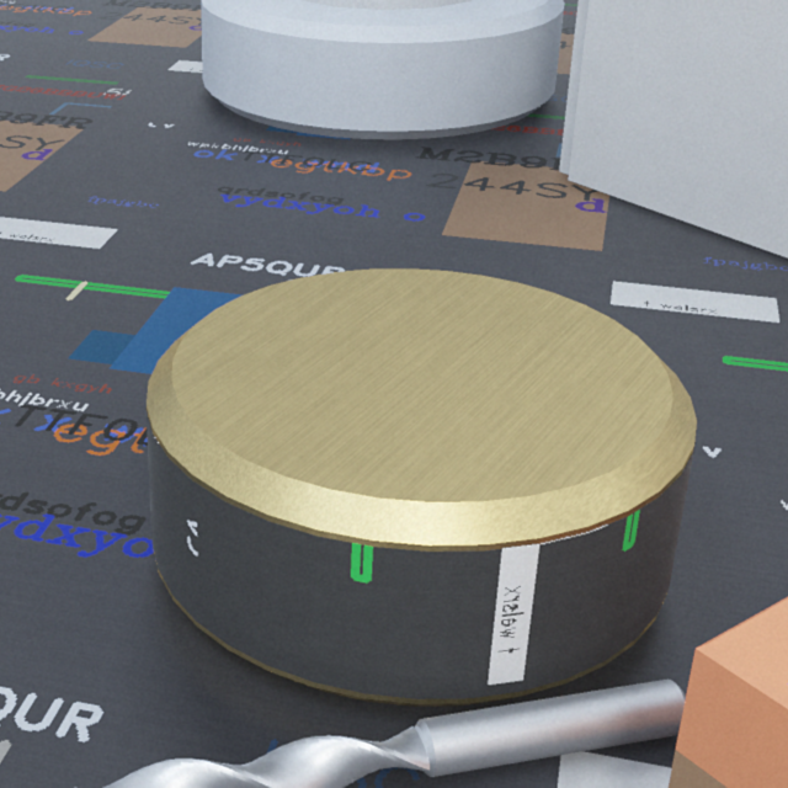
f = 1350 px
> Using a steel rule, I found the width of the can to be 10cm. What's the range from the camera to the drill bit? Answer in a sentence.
The drill bit has a depth from the camera of 22.7cm.
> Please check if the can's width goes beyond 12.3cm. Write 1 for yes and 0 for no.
0
